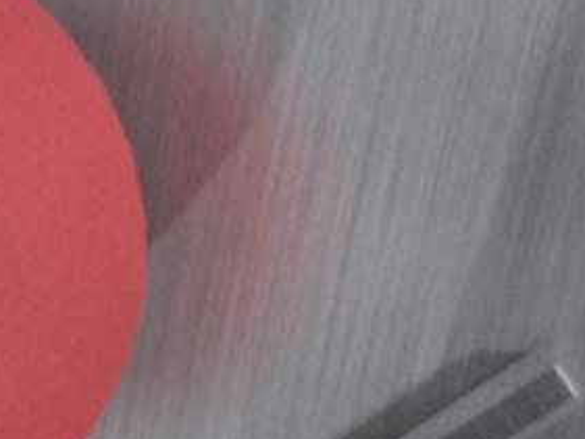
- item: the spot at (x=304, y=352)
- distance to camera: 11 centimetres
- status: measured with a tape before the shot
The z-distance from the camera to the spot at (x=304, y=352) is 11 centimetres.
